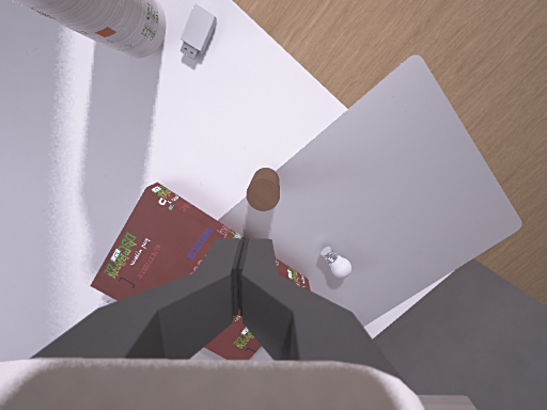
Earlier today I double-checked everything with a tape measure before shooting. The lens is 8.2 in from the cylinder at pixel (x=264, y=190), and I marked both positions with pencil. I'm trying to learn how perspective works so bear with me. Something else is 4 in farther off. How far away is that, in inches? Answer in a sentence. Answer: That would be 12.2 in.
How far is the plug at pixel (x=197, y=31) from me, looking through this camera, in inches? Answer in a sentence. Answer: That's 8.7 in.
